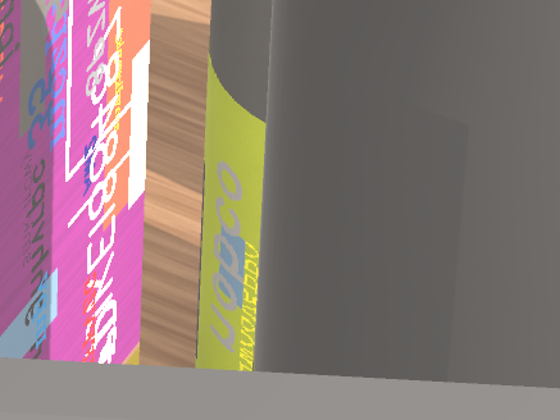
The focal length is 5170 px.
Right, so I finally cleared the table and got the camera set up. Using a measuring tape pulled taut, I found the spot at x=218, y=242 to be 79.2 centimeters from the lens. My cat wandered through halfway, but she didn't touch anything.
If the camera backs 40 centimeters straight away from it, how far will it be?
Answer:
It works out to 119.2 centimeters.
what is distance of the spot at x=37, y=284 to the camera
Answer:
The depth is 73 centimeters.
